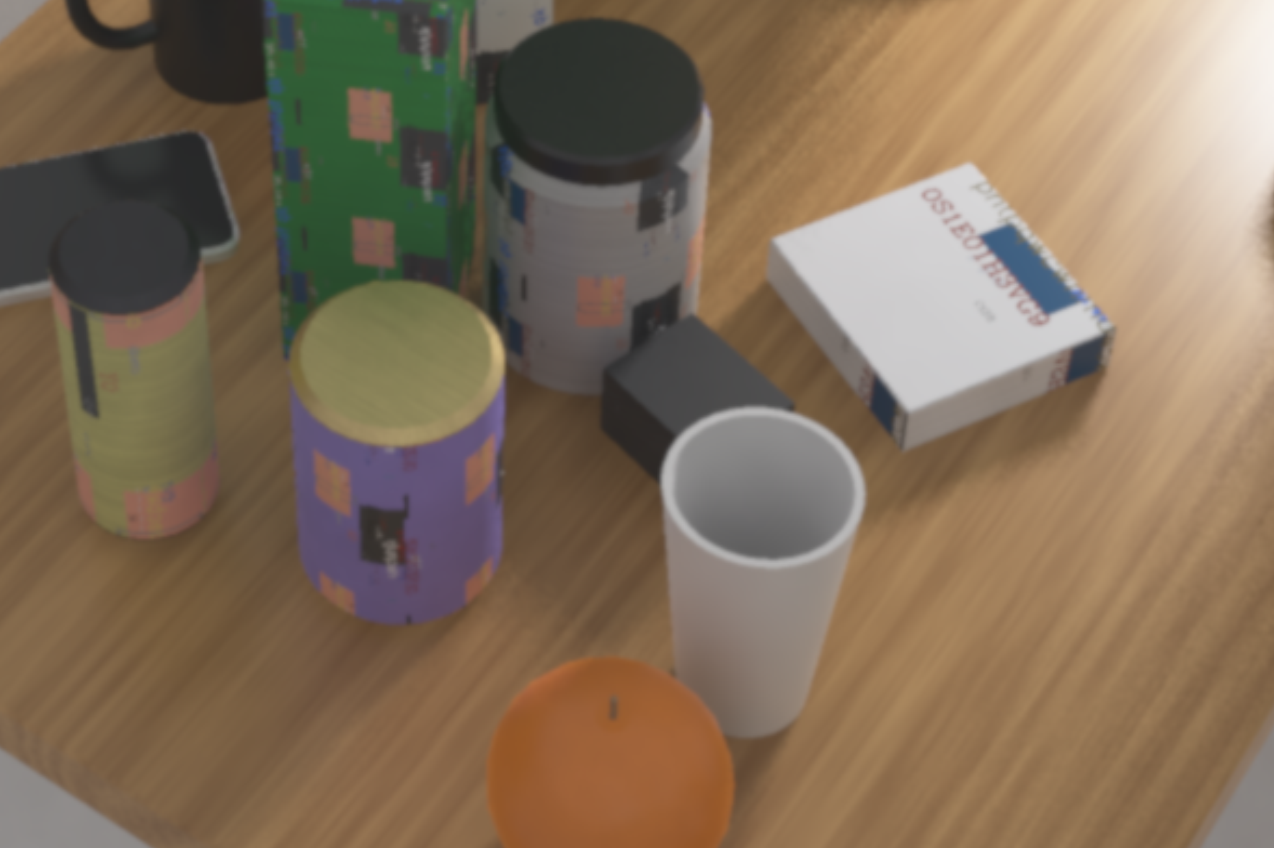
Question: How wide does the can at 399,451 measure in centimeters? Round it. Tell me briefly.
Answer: My estimate is 7 cm.

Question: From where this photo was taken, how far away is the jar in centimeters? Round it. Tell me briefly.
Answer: 111 cm.

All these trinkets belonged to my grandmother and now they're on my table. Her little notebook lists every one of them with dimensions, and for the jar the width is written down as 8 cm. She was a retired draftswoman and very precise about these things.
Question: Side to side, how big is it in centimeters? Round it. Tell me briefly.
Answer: 8 cm wide.

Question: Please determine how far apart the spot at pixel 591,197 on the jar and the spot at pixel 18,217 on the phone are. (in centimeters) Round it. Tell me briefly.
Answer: 27 cm

